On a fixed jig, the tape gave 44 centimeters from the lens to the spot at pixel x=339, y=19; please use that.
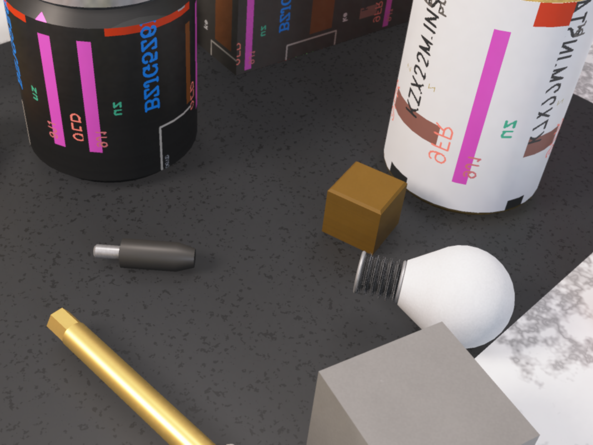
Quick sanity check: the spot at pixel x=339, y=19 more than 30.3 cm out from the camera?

Yes.

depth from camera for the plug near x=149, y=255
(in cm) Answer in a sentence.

It's 29.8 cm away.

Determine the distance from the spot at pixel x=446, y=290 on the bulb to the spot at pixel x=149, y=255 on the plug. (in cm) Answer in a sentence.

It comes to 11.4 cm.

